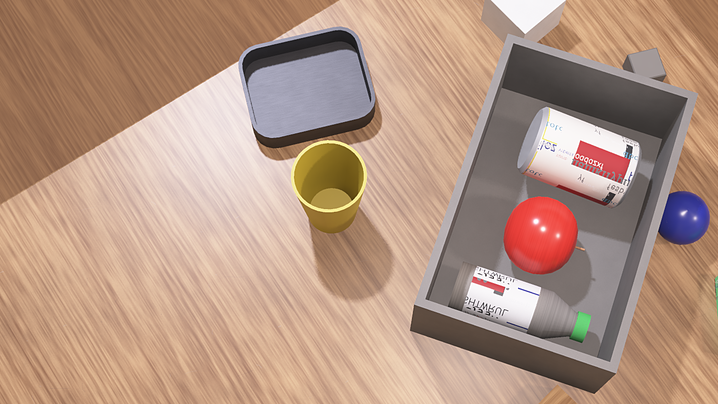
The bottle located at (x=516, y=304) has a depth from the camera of 1.3 m.
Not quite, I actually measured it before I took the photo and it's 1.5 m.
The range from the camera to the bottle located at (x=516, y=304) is 1.5 m.
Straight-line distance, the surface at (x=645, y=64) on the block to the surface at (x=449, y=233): 0.4 m.
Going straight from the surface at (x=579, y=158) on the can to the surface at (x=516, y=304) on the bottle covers 0.2 m.
